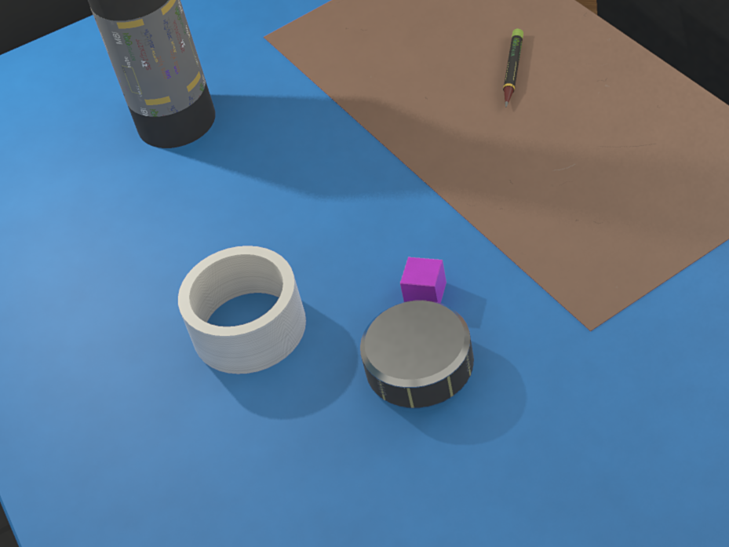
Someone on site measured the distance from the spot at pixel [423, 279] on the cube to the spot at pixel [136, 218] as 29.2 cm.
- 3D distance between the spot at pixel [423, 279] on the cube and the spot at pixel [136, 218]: 29.2 cm
